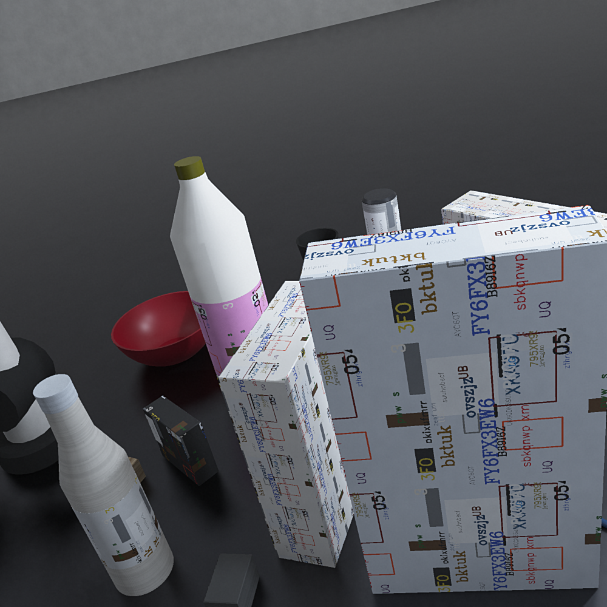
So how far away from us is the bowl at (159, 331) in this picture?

about 1.005 m

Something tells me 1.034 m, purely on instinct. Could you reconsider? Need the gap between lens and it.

about 1.005 m

